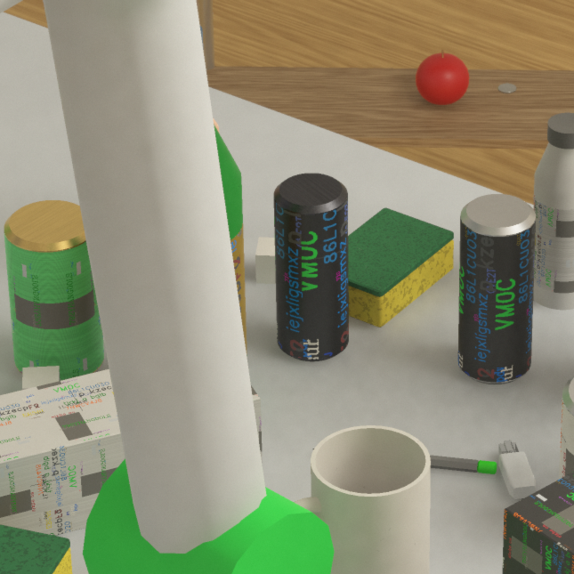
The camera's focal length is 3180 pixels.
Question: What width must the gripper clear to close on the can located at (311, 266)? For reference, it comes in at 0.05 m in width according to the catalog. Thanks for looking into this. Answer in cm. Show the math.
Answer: Actual span ~ 5.0 cm (as stated)
Answer: 5.0 cm
